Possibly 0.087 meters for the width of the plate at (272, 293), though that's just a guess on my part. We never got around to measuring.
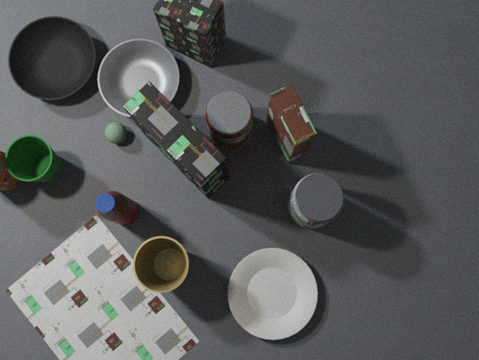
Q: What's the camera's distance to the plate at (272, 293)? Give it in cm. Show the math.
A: Actual span ≈ 15.9 cm
Opposite edges: (227, 293), (317, 293)
Span in pixels = 317 - 227 = 90 px
Focal length ≈ 570 px
Distance from the camera = focal length · actual span / span in pixels = 570 · 15.9 / 90 = 100.7 cm
